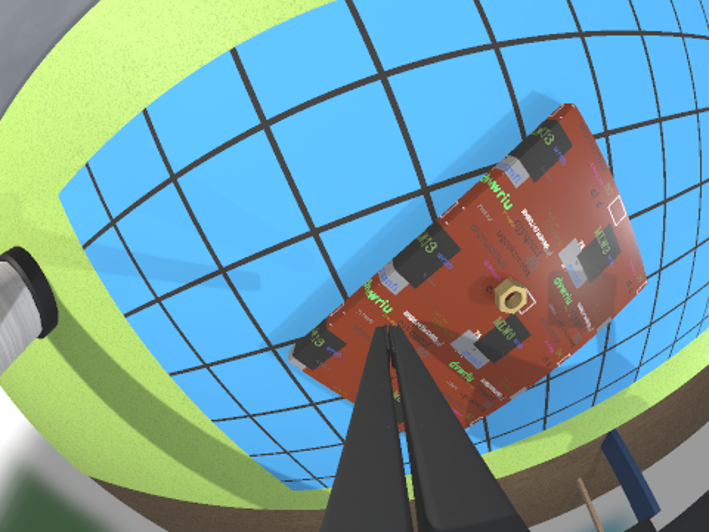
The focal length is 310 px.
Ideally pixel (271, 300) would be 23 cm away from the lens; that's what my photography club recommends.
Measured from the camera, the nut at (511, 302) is 15.5 cm away.
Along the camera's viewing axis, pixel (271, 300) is 17.4 cm out.
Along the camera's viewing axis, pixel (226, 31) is 11.1 cm out.
